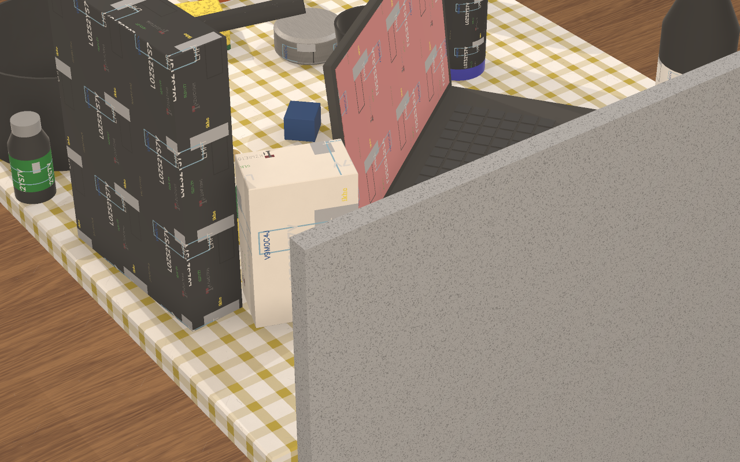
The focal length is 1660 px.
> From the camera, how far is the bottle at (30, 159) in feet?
5.5 ft
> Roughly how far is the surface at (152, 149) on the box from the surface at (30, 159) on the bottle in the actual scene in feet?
0.9 ft
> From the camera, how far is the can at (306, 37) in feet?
6.3 ft
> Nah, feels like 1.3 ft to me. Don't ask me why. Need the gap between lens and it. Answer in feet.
6.3 ft
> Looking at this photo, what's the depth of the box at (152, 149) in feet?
4.8 ft
